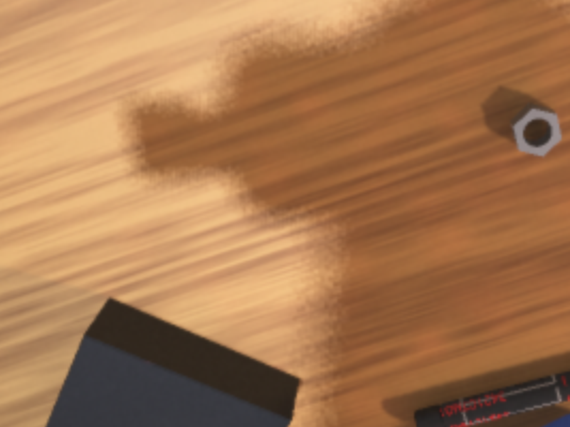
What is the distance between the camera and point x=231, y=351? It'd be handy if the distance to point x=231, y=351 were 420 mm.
I'd estimate 338 mm.
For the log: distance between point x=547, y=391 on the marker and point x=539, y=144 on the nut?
They're about 106 mm apart.
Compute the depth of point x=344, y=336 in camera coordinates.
That's 332 mm.
